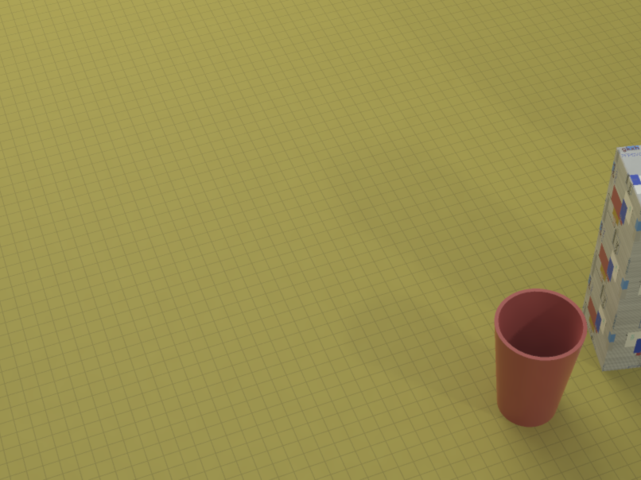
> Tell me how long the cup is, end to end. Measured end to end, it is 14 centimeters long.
From what you told me, 14 centimeters.
